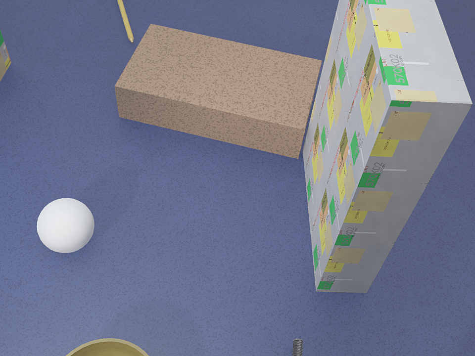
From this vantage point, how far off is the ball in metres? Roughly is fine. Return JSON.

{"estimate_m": 0.54}

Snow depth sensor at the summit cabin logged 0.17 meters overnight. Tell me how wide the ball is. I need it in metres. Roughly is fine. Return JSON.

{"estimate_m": 0.05}

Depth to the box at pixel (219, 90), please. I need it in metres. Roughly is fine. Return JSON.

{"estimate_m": 0.67}

